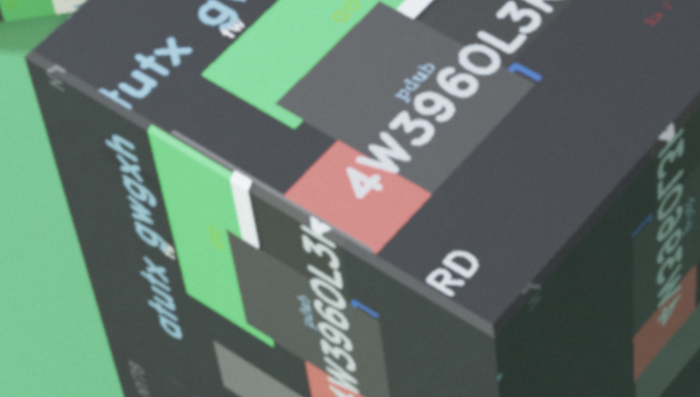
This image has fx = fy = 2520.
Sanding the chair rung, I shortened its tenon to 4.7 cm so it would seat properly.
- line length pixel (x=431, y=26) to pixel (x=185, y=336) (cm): 5.4
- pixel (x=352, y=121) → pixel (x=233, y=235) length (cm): 1.9
